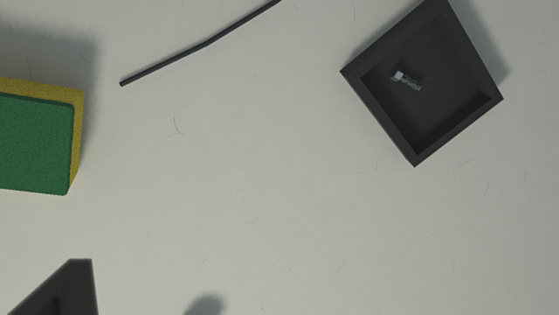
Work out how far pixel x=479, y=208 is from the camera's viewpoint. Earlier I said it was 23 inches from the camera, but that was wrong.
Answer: roughly 17.7 inches
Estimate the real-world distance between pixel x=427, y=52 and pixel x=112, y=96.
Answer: roughly 9.7 inches
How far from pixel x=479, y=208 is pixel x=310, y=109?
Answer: roughly 8.1 inches
